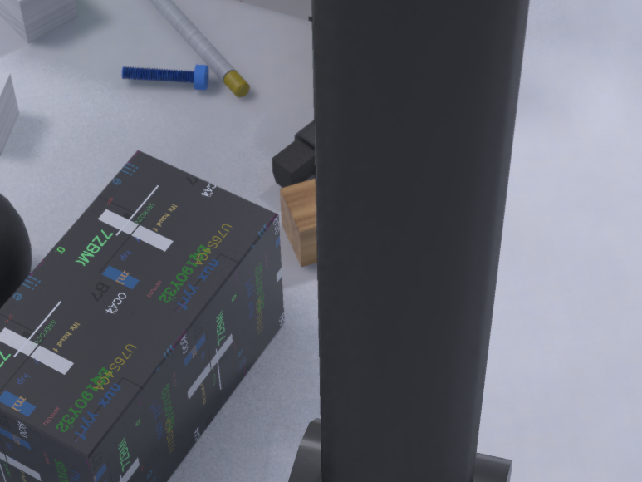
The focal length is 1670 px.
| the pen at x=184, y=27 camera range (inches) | 30.7 |
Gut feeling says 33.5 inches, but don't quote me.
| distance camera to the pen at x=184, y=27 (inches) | 30.7 |
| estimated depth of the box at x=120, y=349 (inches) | 23.2 |
